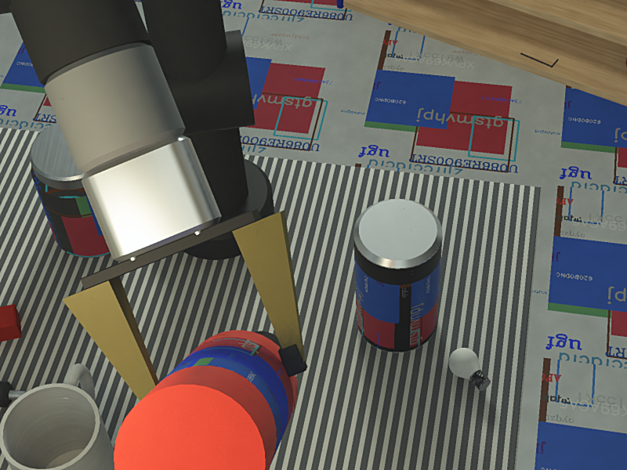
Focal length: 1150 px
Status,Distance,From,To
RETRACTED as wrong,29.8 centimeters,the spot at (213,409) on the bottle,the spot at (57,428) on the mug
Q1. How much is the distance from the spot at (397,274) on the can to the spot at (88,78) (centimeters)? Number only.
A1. 36.5

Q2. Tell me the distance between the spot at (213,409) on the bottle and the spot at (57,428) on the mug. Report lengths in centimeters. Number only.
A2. 43.9

